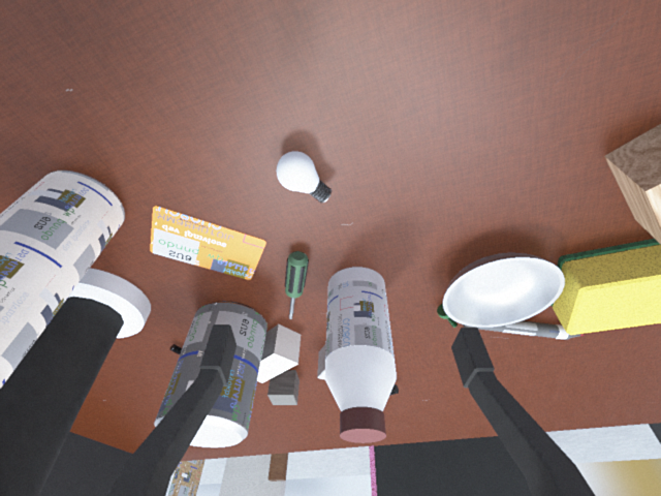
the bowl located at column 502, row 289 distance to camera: 0.292 meters
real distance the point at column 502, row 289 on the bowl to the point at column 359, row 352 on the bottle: 0.154 meters
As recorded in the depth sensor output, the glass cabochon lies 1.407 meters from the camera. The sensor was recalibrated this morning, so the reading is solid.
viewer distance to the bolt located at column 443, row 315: 0.306 meters
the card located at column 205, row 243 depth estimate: 0.264 meters
